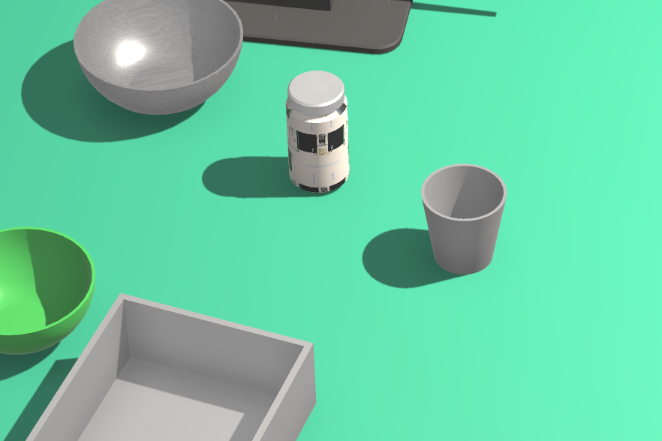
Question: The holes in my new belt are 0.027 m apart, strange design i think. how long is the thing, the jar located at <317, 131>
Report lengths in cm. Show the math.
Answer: Depth ≈ 250.1 cm
Edges: (315, 70), (319, 192)
Apparent size = sqrt((319 - 315)^2 + (192 - 70)^2) = 122 px
Focal length ≈ 2540 px
True size = depth * apparent size / focal length = 250.1 * 122 / 2540 = 12.0 cm
